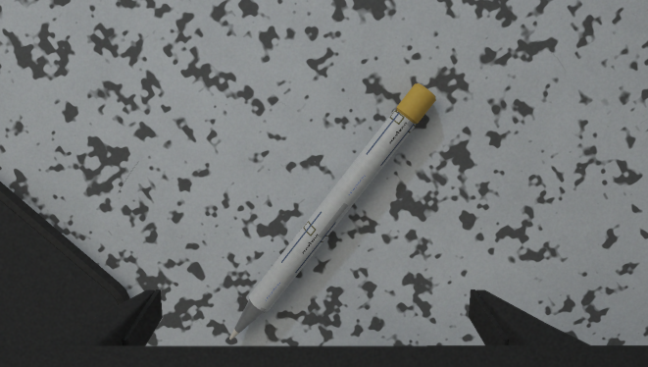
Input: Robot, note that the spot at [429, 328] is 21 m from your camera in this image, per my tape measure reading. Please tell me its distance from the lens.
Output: Roughly 20.9 cm. The 21 m figure must have the wrong number or unit.
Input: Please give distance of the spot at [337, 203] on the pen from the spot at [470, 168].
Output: 5.5 cm
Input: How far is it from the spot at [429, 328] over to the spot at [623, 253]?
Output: 8.3 cm
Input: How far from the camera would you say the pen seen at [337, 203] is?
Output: 18.8 cm
